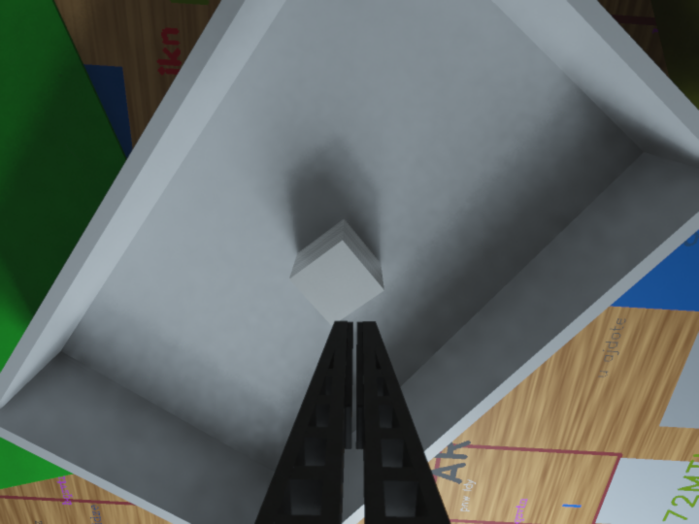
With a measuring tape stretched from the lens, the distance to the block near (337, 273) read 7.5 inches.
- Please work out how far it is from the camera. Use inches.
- 7.5 inches
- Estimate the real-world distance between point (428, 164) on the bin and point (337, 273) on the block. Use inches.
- 2.5 inches
